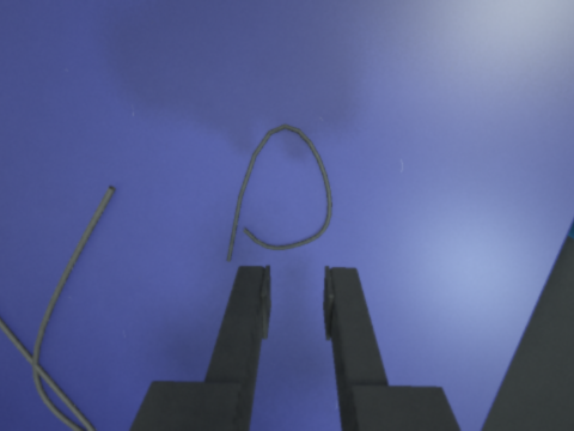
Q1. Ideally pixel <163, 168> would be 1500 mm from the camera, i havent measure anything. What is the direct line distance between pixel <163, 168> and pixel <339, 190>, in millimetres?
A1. approx. 129 mm

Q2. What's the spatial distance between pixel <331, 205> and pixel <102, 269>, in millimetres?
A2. approx. 202 mm

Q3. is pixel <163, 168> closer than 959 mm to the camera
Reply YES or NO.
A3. YES

